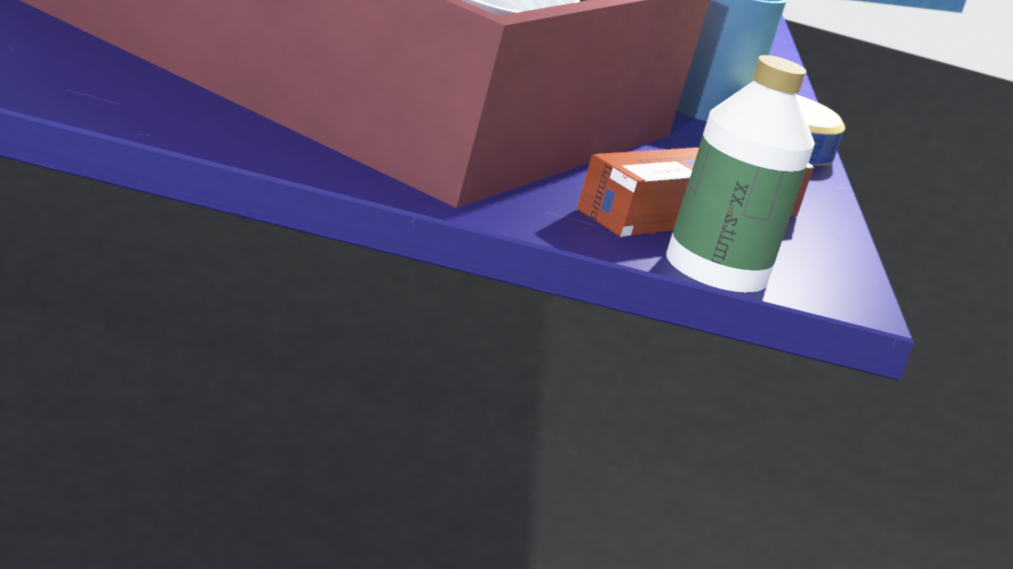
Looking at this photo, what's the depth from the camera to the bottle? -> 1063mm
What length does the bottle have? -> 145mm
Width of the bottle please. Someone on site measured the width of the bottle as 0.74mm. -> 0.74mm can't be right. It looks like about 66mm.
